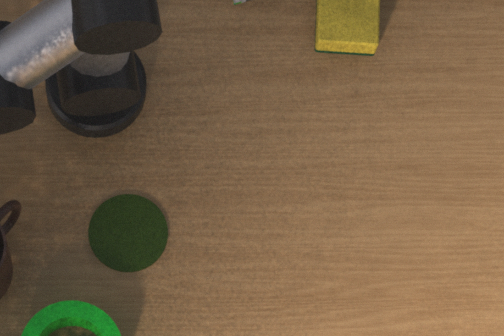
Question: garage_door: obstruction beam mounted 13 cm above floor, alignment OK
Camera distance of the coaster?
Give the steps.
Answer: Physical size ≈ 8.7 cm
Endpoints: (88, 233), (167, 233)
Size in pixels = 167 - 88 = 79 px
Focal length ≈ 1710 px
Depth = focal length × physical size / size in pixels = 1710 × 8.7 / 79 = 188.3 cm
